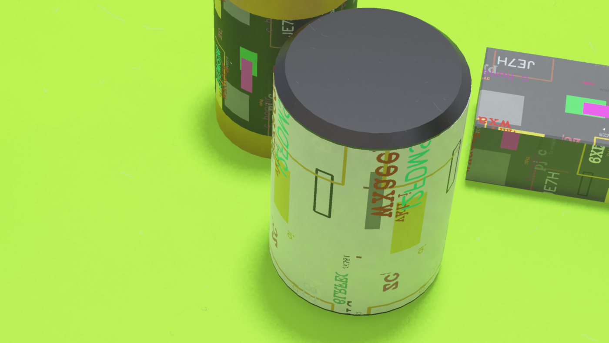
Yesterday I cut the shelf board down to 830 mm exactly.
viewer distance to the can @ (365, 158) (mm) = 525
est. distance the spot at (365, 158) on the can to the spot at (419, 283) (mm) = 91
